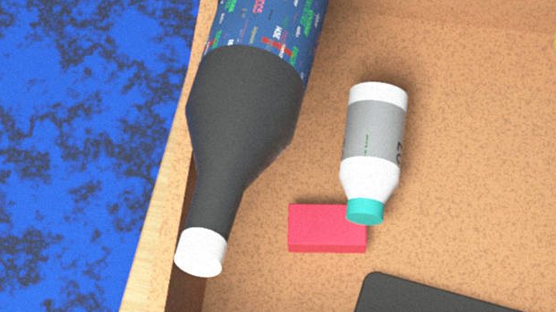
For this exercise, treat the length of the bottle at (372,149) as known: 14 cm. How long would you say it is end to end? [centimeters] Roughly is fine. 14 cm
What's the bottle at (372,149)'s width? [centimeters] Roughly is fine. around 6 cm
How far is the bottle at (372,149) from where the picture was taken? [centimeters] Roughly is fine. around 118 cm
